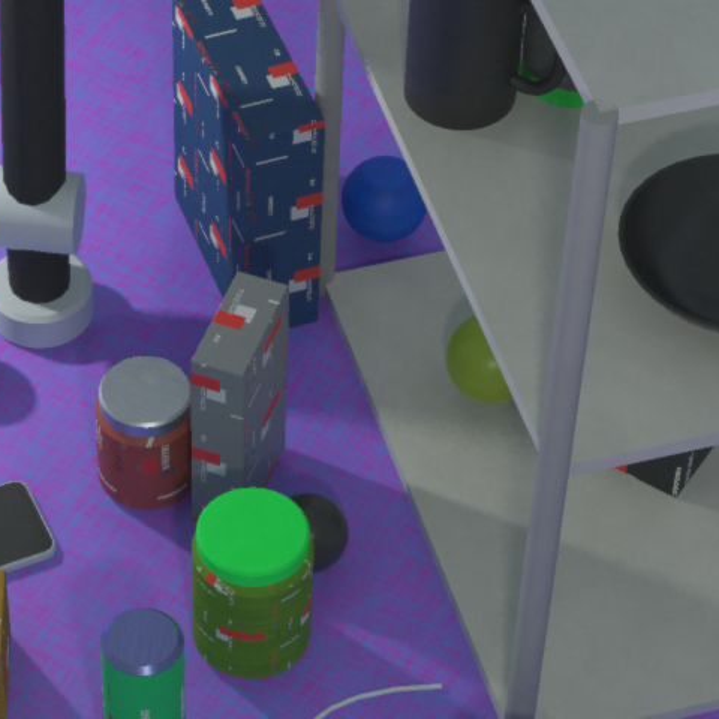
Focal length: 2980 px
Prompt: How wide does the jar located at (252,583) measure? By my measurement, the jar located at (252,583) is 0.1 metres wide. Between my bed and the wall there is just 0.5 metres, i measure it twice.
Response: 0.1 metres

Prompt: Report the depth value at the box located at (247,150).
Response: 2.63 metres

